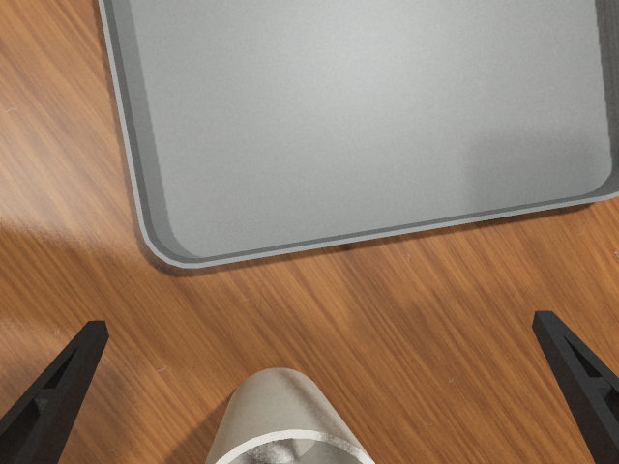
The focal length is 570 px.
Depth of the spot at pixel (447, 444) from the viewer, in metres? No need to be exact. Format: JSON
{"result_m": 0.31}

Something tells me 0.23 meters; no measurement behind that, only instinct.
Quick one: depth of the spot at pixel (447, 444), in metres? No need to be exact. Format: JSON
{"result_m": 0.31}

